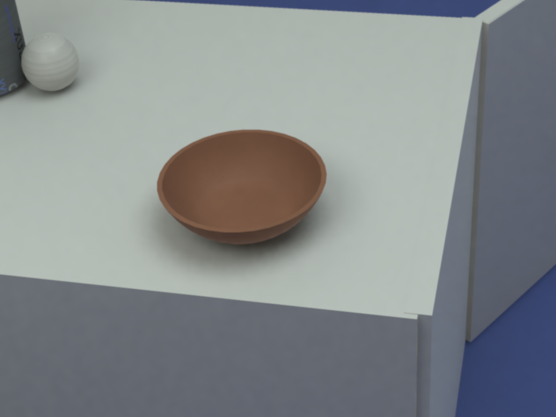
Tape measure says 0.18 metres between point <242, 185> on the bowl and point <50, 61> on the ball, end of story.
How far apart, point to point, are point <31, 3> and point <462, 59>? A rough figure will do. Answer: 0.35 metres
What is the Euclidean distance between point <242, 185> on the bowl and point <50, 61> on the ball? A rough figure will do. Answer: 0.18 metres
